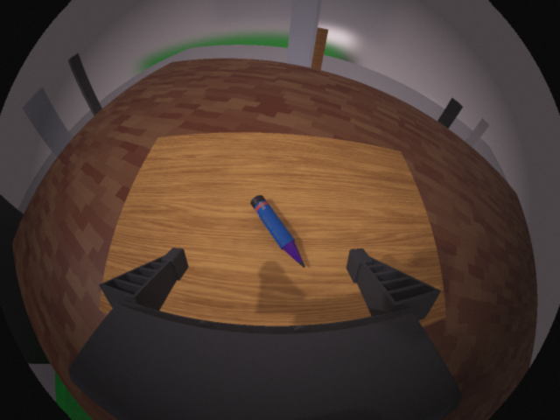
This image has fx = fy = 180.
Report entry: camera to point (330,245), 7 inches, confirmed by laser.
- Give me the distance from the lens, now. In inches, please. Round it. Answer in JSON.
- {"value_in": 7}
